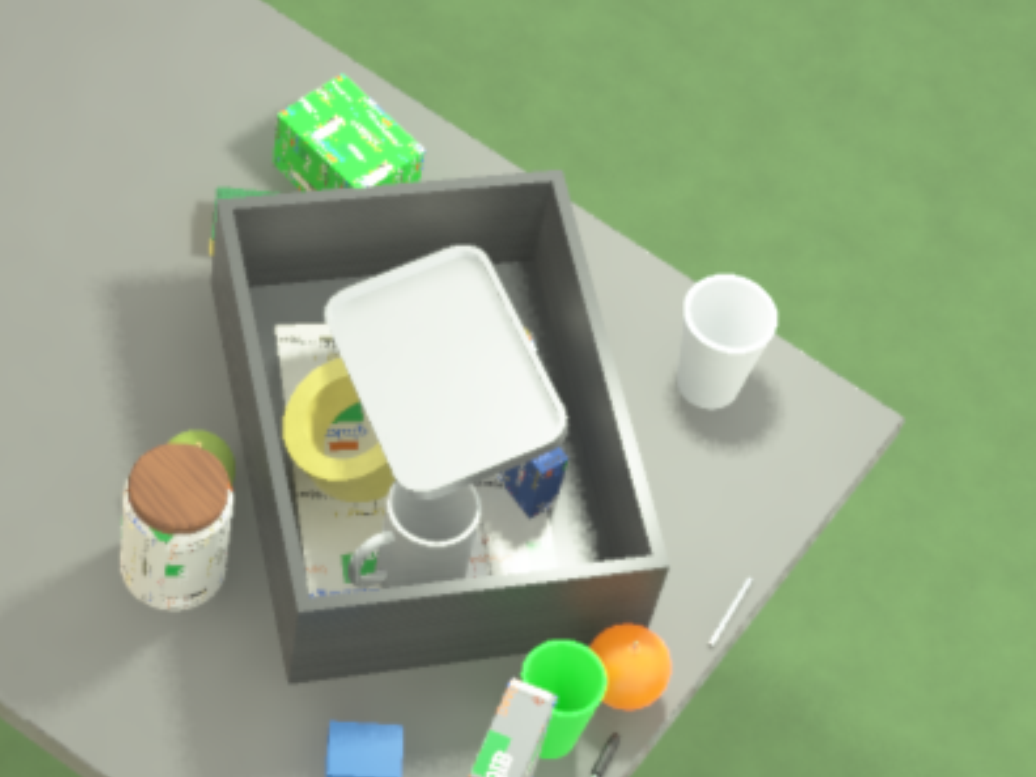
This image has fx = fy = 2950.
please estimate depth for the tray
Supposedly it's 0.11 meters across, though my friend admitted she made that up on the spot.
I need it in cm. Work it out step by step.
Actual span ≈ 14.7 cm
Opposite edges: (364, 407), (526, 335)
Apparent span = √((526 − 364)² + (407 − 335)²) = 177 px
Distance from the camera = focal length × actual span / apparent span = 2950 × 14.7 / 177 = 245.0 cm
